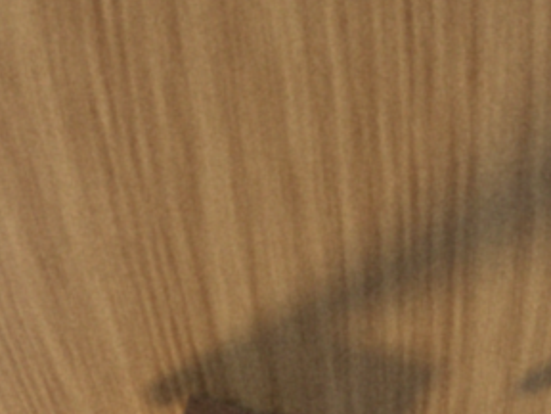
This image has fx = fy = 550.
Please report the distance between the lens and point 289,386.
~4.5 inches.
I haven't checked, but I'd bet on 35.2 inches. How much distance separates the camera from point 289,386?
~4.5 inches.
